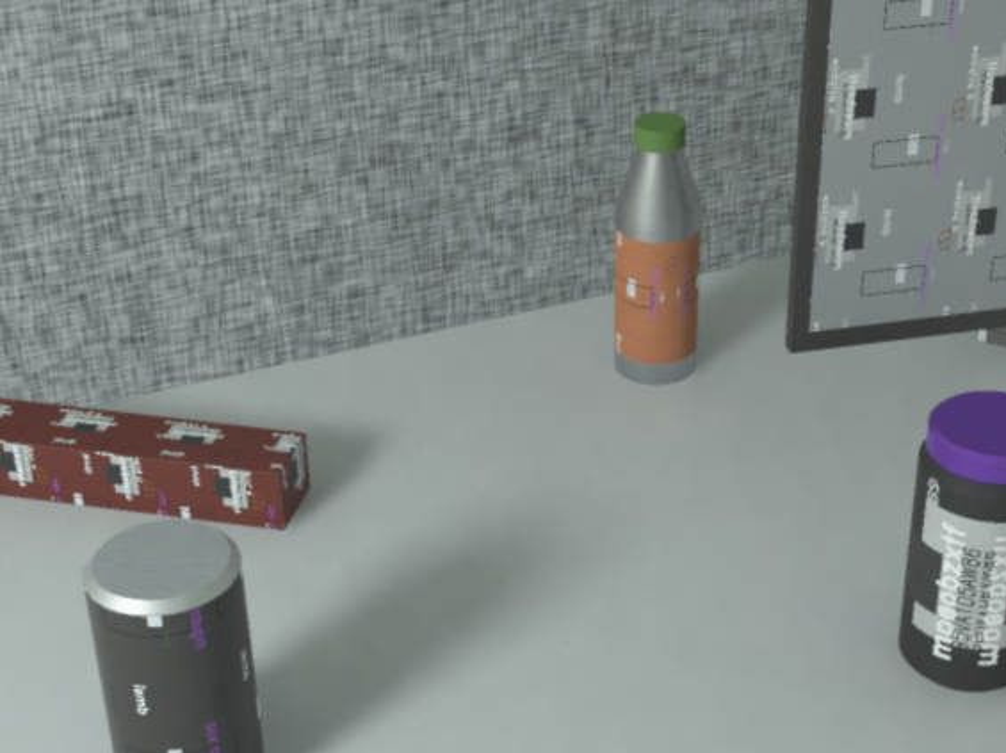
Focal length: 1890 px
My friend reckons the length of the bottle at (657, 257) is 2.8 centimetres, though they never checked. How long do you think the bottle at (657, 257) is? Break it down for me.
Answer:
Depth ≈ 112.2 cm
Edge pixels: (652, 383), (662, 113)
Apparent size = √((662 − 652)² + (383 − 113)²) = 270 px
Physical size = depth × apparent size ÷ focal length = 112.2 × 270 ÷ 1890 = 16.0 cm
